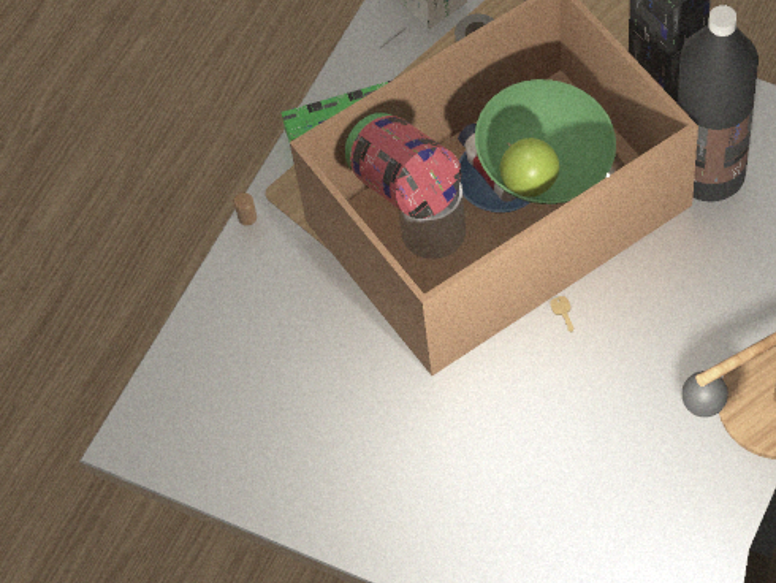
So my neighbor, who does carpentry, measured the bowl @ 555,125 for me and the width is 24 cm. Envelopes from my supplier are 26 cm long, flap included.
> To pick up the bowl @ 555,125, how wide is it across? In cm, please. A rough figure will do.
24 cm.
